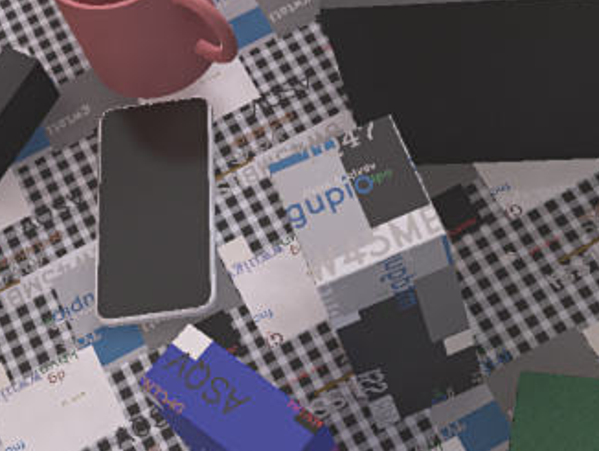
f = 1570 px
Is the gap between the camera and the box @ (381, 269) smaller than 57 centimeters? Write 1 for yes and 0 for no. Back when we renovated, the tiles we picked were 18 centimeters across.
0

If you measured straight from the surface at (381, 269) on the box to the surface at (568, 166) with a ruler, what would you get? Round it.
25 centimeters

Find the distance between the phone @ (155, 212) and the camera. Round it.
99 centimeters

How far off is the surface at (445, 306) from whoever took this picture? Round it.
80 centimeters

